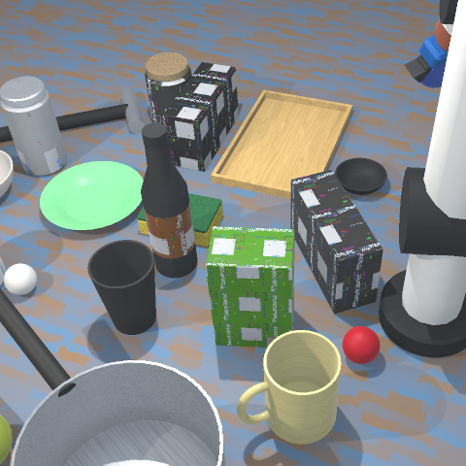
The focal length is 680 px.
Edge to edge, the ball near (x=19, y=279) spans 41 millimetres.
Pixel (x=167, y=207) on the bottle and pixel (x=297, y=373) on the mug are 260 millimetres apart.
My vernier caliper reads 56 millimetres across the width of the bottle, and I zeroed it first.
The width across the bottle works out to 56 millimetres.
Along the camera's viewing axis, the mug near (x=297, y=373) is 804 millimetres out.
